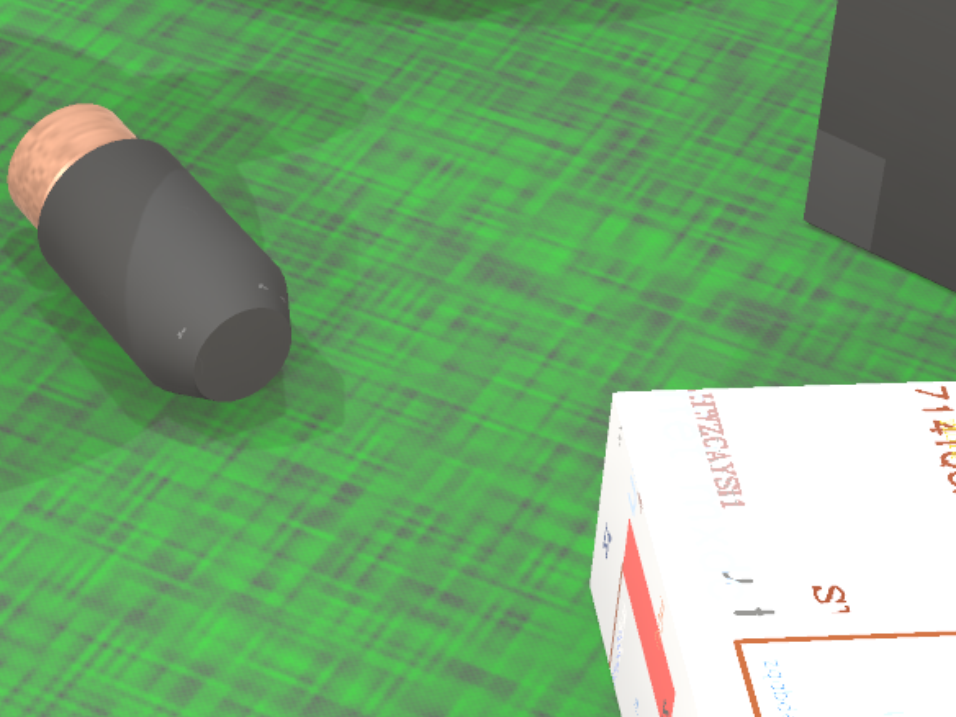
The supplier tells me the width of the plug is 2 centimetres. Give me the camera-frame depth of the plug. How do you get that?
Real size ≈ 2.0 cm (your figure)
Edge pixels: (90, 311), (212, 196)
Size in the image = √((212 - 90)² + (311 - 196)²) = 168 px
Focal length ≈ 3600 px
Depth = focal length × real size / size in the image = 3600 × 2.0 / 168 = 42.9 cm
